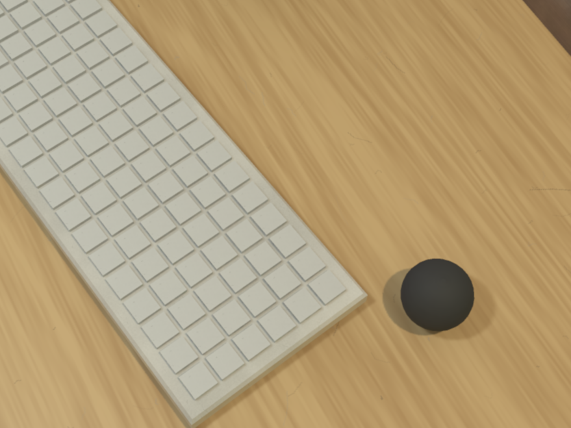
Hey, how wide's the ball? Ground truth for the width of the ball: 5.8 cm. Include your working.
Actual size = 5.8 cm (your figure)
Answer: 5.8 cm
